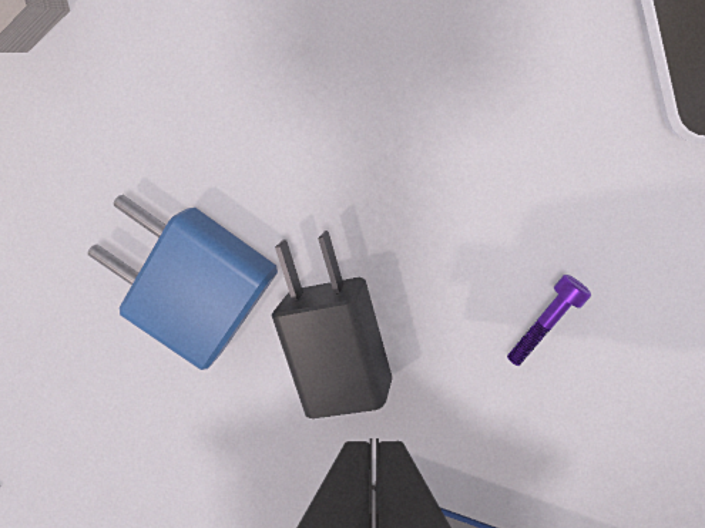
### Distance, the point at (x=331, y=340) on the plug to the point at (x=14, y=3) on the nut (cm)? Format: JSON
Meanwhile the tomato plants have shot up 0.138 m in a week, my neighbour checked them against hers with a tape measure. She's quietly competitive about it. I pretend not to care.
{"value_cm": 11.5}

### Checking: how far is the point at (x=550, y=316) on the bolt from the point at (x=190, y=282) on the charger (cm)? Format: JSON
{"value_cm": 10.3}

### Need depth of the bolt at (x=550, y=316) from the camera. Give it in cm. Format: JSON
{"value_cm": 16.1}

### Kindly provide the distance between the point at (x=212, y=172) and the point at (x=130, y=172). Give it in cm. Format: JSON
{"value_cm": 2.6}

